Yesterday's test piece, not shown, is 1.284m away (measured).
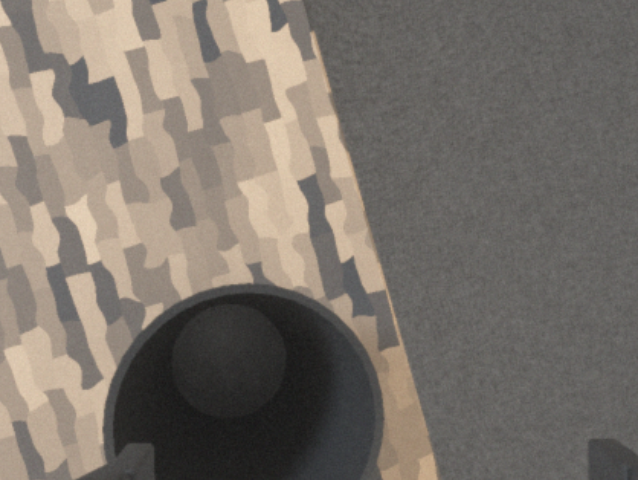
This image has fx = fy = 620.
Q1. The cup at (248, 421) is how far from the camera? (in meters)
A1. around 0.293m

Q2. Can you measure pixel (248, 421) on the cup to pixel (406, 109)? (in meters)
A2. around 1.073m

